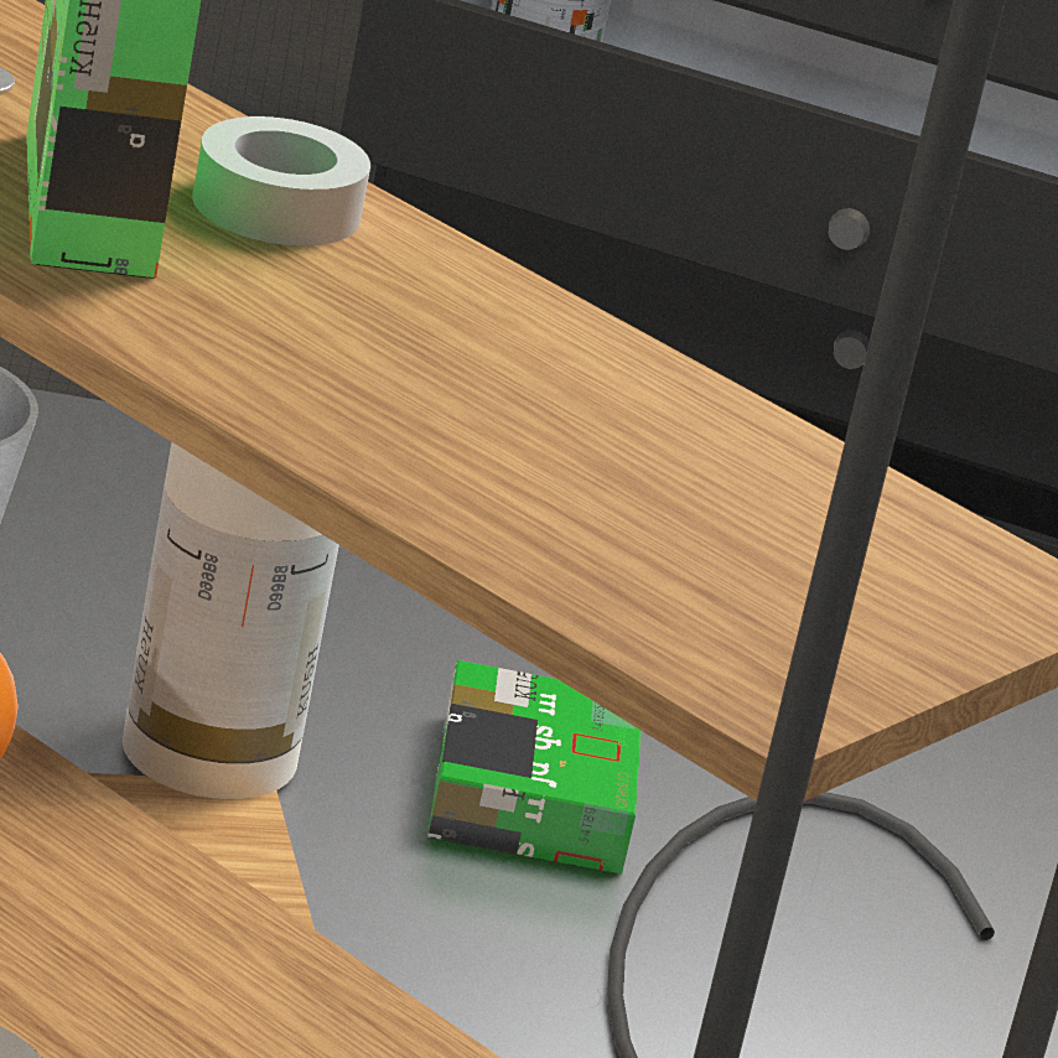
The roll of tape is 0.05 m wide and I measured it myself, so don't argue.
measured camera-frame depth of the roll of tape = 1.31 m.
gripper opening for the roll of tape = 0.05 m.
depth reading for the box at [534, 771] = 1.55 m.
